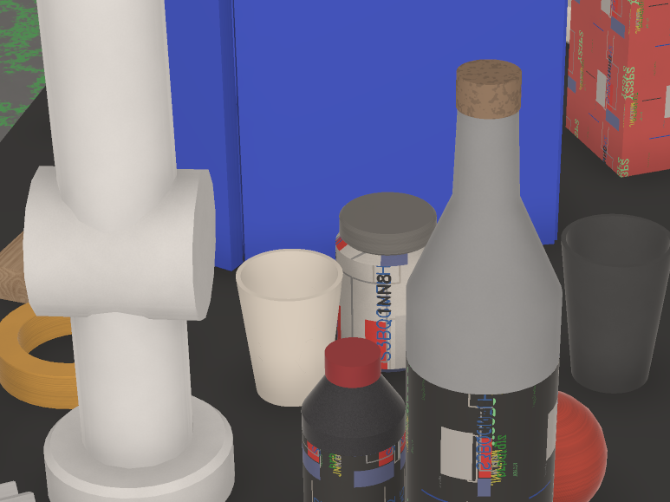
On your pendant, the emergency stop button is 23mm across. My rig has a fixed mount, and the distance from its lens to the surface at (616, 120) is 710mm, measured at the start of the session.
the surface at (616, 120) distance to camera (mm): 710
